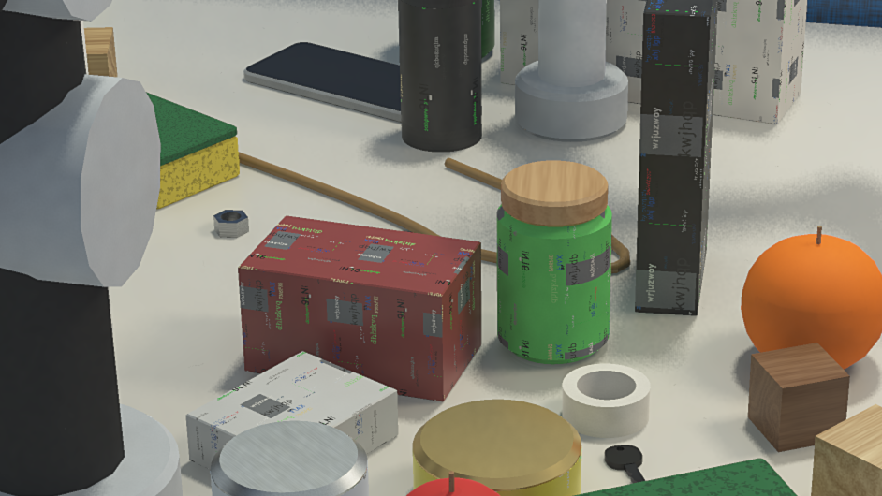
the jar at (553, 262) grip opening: 6.3 centimeters
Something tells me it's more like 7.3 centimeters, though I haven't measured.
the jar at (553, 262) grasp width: 6.3 centimeters
